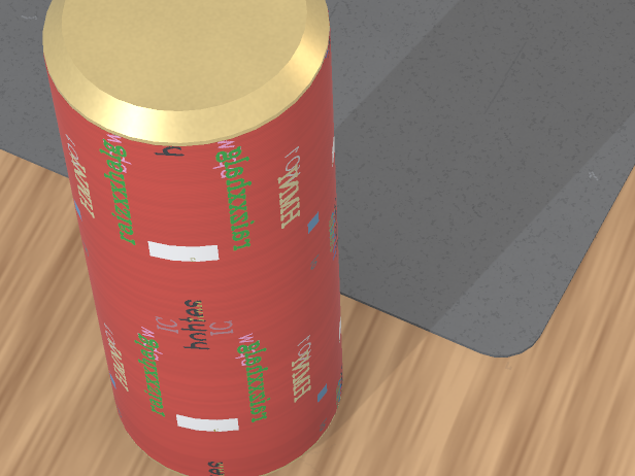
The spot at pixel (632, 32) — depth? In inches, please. 22.1 in
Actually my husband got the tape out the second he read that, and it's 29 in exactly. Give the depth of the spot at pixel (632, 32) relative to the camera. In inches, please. 29 in
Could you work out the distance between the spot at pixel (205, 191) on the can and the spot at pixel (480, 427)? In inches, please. 6.6 in
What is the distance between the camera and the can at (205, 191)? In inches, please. 20.4 in
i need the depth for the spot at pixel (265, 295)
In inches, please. 22.1 in
